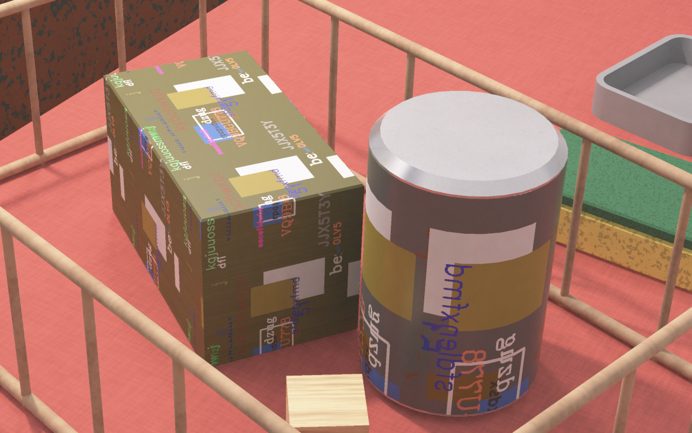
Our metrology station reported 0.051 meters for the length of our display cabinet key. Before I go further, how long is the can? 0.126 meters
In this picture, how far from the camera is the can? 0.501 meters
